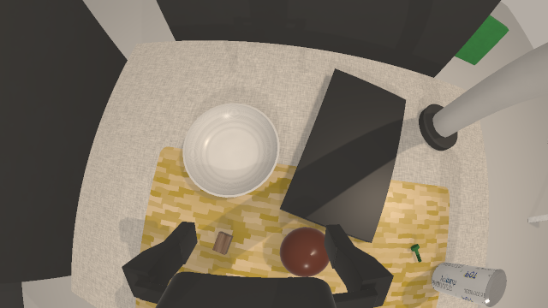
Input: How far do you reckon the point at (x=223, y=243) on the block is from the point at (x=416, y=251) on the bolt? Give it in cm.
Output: About 29.7 cm.
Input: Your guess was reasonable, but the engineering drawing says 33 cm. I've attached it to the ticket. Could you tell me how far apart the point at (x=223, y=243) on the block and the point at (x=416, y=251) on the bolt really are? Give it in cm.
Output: 33 cm.
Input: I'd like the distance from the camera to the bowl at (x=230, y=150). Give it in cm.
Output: About 37.8 cm.
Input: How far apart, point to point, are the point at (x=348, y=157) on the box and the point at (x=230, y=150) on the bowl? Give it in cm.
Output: About 19.6 cm.
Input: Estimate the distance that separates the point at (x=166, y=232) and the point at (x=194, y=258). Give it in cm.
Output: About 6.7 cm.
